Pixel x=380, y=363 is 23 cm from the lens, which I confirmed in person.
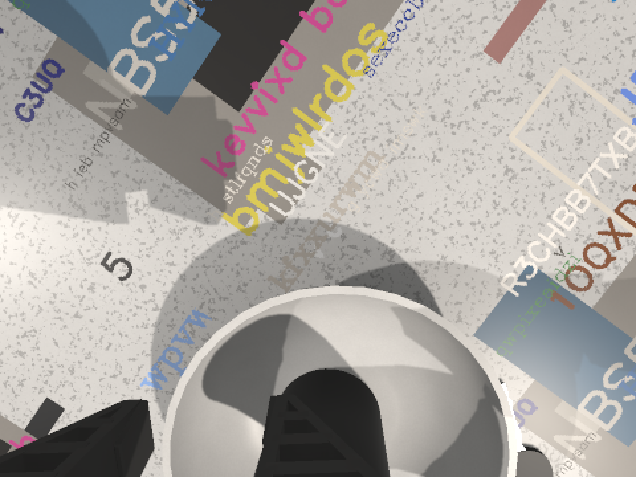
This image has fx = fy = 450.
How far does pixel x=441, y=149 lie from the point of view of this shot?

The depth is 22 cm.

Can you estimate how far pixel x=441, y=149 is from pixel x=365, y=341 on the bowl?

Straight line: 10 cm.

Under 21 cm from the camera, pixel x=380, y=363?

no

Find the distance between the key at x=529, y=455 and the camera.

It's 23 cm away.

